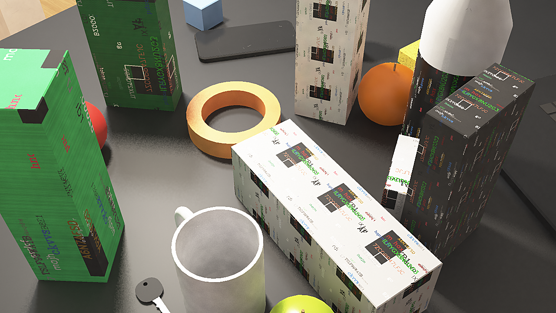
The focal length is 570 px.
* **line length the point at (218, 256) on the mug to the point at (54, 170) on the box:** 170 mm
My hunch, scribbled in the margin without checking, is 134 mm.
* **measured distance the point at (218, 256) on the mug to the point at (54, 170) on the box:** 170 mm
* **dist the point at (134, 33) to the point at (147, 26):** 19 mm
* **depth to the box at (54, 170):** 423 mm
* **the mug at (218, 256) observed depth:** 522 mm
